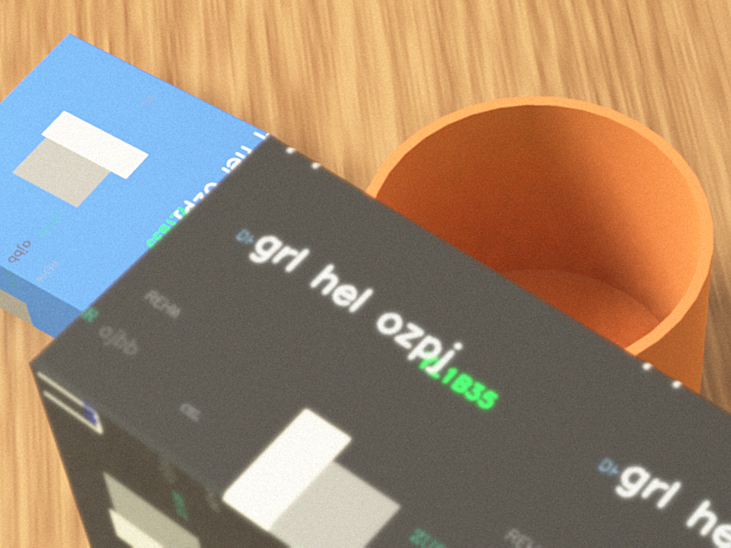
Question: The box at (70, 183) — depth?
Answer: 67cm.

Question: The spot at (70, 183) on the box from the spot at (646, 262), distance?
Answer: 17cm.

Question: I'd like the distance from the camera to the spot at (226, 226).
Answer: 32.6cm.

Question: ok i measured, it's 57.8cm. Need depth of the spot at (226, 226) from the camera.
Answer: 57.8cm.

